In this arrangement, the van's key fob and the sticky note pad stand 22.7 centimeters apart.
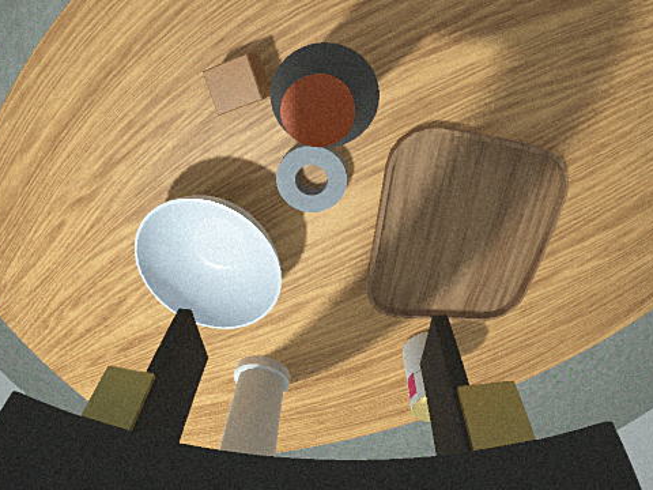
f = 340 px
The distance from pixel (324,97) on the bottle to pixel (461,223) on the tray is 28.3 centimeters.
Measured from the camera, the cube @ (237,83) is 25.6 centimeters away.
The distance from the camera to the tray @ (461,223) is 36 centimeters.
